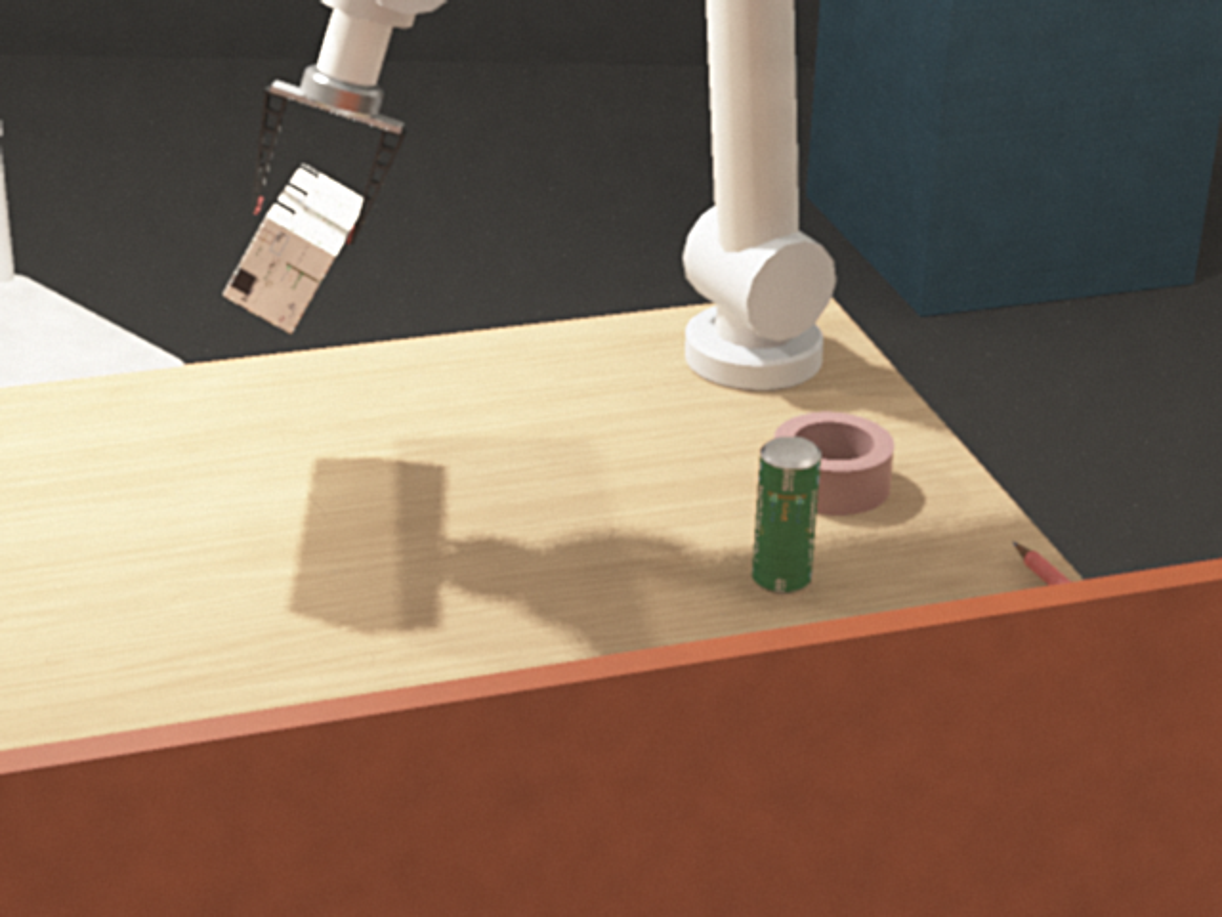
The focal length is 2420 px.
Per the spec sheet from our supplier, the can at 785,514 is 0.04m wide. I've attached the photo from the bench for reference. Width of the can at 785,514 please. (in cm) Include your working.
True size = 4.0 cm, as given
So the width is 4.0 cm.
